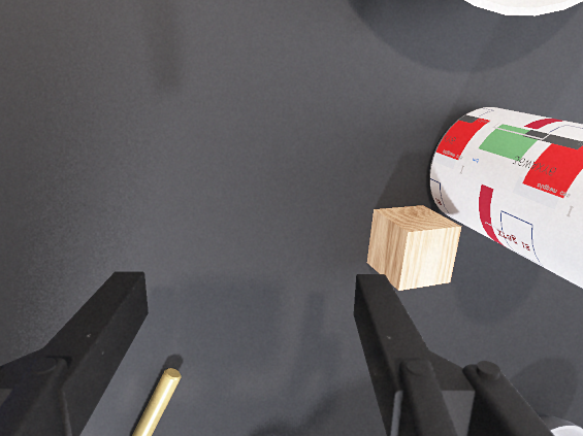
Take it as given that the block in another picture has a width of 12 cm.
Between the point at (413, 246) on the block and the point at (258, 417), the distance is 14.2 cm.
